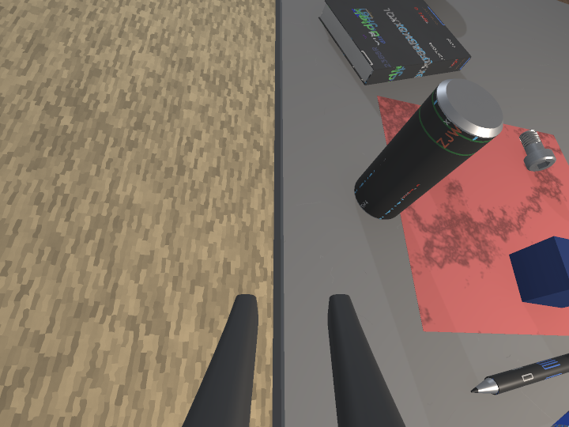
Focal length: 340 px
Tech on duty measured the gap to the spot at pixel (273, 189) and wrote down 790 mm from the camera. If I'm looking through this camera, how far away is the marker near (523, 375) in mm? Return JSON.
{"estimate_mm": 210}
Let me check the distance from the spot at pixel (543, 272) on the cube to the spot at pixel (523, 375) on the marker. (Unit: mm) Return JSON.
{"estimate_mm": 74}
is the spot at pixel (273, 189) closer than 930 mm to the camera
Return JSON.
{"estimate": true}
